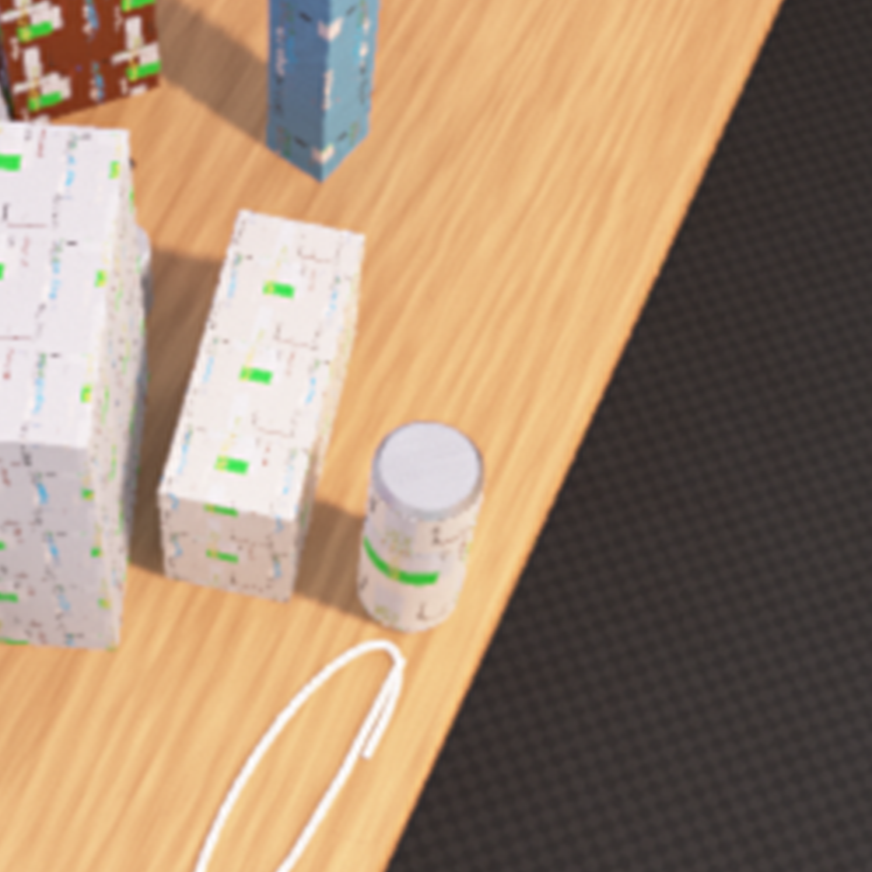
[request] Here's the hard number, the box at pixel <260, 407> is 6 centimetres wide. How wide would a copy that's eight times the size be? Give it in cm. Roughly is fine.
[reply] 48 centimetres
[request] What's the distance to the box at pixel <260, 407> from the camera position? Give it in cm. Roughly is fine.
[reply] approx. 84 centimetres
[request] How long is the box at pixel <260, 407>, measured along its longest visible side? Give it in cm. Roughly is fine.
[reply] approx. 16 centimetres
